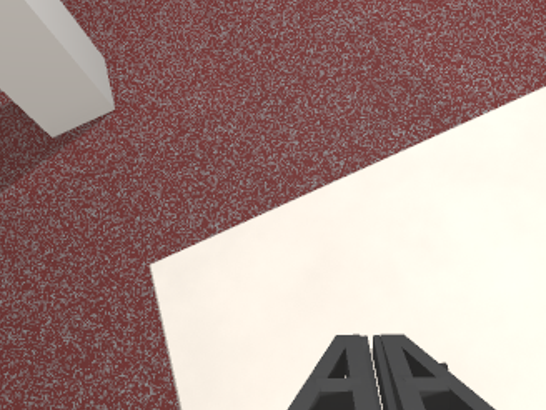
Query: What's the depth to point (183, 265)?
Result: about 410 mm
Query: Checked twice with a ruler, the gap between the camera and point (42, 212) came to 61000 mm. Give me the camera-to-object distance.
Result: Roughly 1618 mm. The 61000 mm figure must have the wrong number or unit.
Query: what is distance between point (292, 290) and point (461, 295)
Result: about 112 mm
